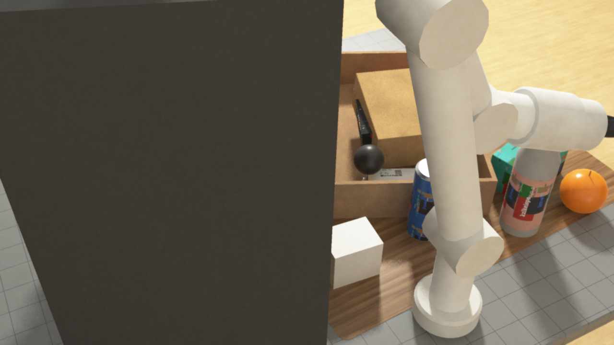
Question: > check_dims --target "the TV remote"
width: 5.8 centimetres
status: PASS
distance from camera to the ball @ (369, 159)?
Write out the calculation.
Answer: Actual span ≈ 4.8 cm
Endpoints: (353, 159), (383, 159)
Apparent span = 383 − 353 = 30 px
Focal length ≈ 700 px
Distance = focal length × actual span / apparent span = 700 × 4.8 / 30 = 112.0 cm
